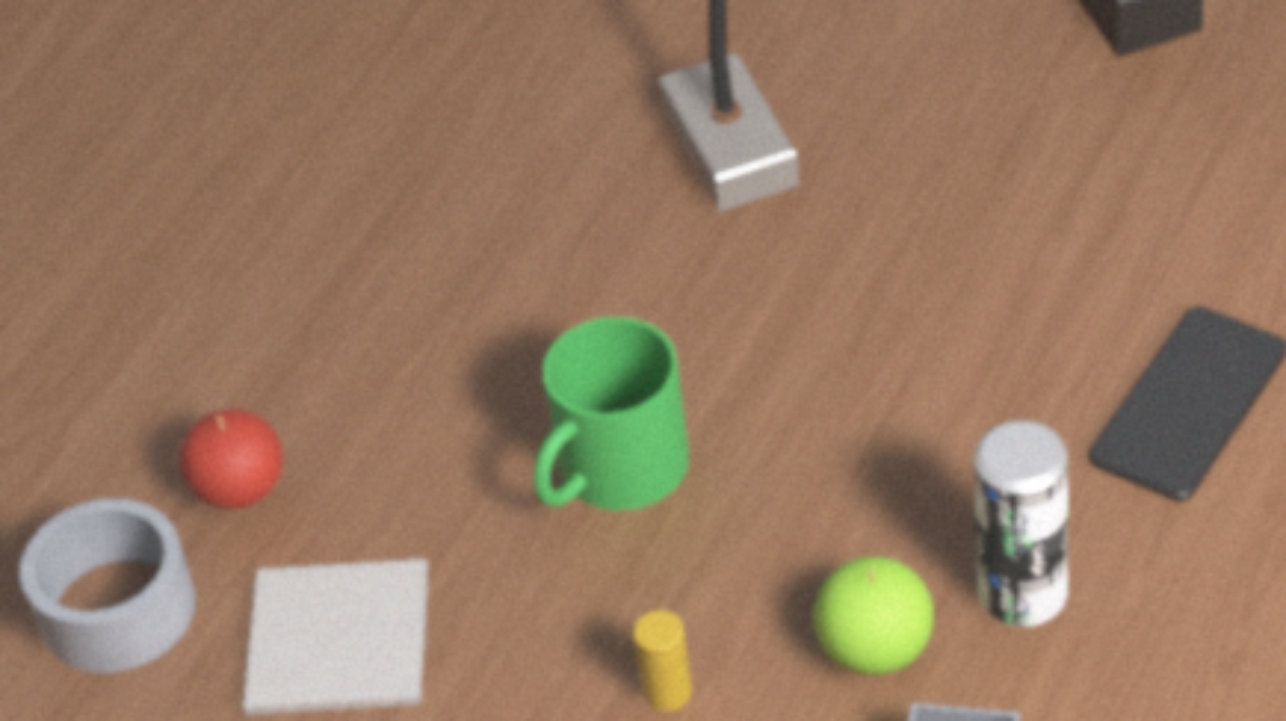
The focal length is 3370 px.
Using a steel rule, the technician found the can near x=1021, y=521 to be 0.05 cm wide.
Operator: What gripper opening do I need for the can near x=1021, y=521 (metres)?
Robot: That 0.05 cm doesn't fit this picture. I'd estimate 0.05 m.
